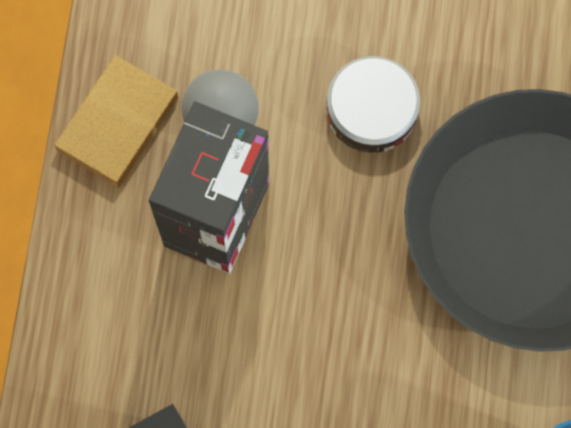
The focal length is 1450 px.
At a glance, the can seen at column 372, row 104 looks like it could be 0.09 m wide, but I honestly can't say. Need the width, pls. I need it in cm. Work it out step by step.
Depth ≈ 131.7 cm
Edge pixels: (326, 104), (419, 104)
Apparent size = 419 - 326 = 93 px
True size = depth · apparent size / focal length = 131.7 · 93 / 1450 = 8.4 cm
